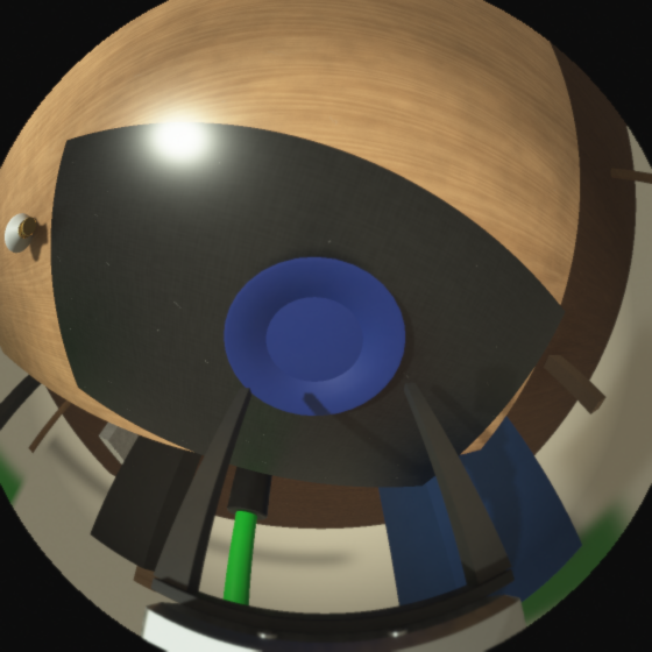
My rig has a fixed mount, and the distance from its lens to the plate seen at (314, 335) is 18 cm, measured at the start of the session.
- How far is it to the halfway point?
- 9 cm
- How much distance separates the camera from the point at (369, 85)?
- 9.6 cm
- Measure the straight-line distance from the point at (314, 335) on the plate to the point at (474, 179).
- 18.9 cm
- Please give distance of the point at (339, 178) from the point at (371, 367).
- 15.1 cm
